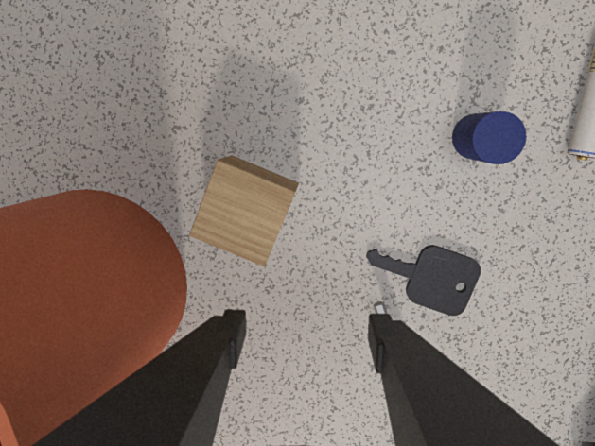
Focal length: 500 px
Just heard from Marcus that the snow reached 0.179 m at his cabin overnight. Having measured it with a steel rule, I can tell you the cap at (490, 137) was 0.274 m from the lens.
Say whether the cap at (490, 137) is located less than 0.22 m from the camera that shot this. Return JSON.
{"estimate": false}
